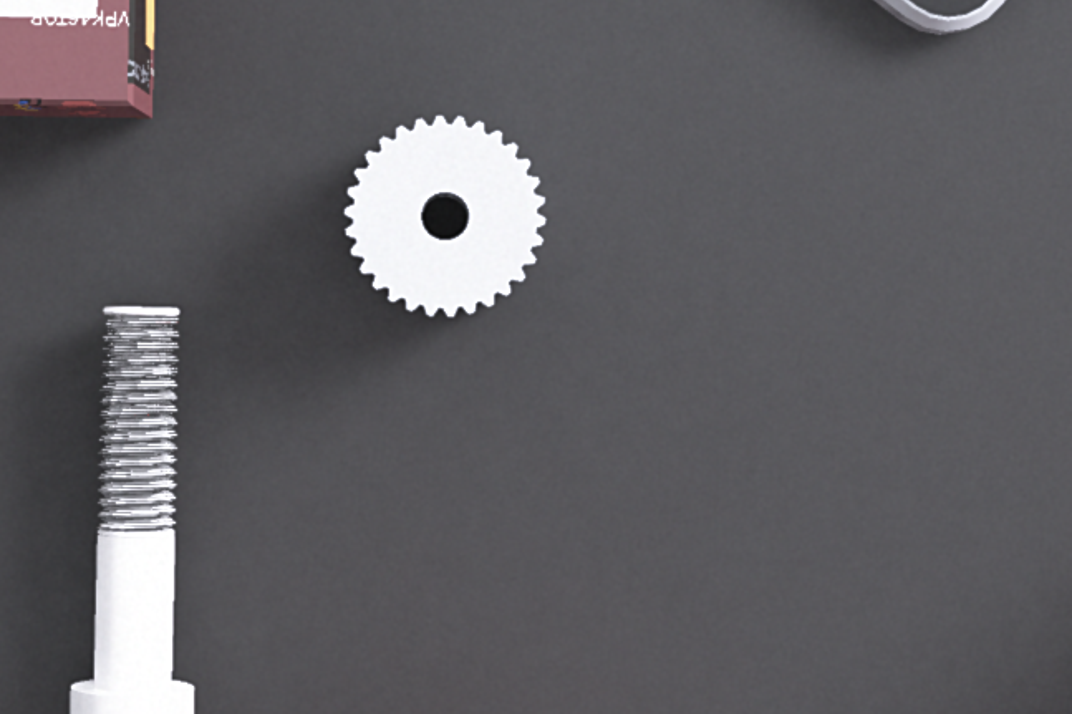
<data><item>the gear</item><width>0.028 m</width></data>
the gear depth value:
0.388 m
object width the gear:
0.028 m
